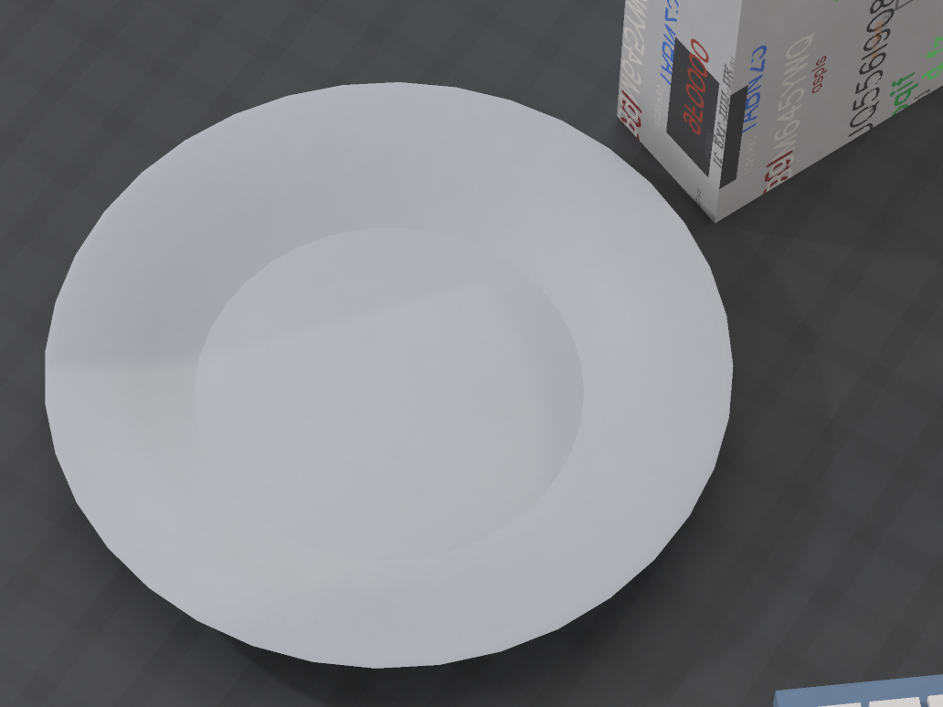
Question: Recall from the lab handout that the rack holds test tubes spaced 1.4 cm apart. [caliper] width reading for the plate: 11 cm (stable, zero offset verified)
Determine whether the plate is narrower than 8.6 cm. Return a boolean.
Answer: False

